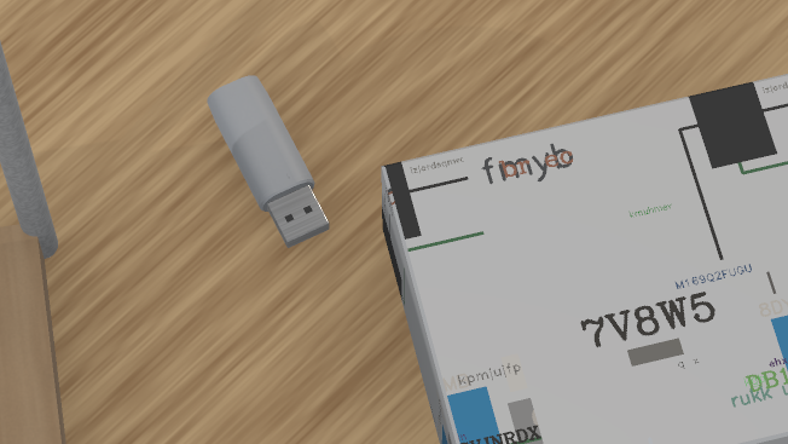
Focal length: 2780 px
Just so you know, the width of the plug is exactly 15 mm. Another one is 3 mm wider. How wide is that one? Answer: It works out to 18 mm.
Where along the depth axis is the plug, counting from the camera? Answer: Depth: 717 mm.
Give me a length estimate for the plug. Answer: 47 mm end to end.
